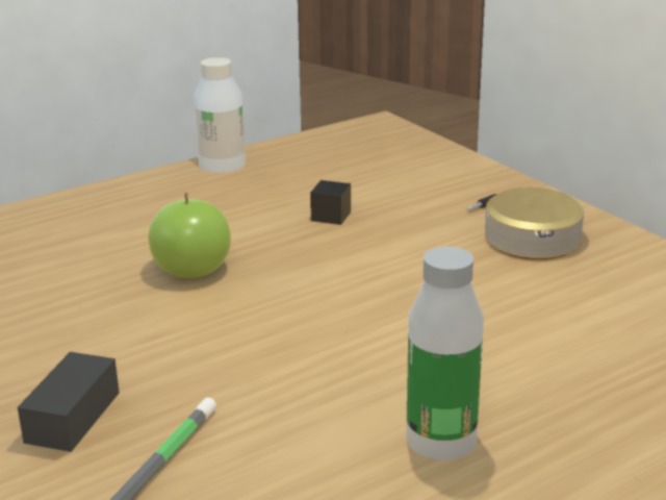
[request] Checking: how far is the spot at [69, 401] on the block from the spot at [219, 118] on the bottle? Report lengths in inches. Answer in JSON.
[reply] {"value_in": 17.9}
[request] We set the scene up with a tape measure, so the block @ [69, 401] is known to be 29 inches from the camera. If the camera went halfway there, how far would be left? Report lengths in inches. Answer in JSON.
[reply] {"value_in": 14.5}
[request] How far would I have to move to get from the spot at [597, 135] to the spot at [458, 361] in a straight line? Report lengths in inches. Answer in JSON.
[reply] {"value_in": 26.3}
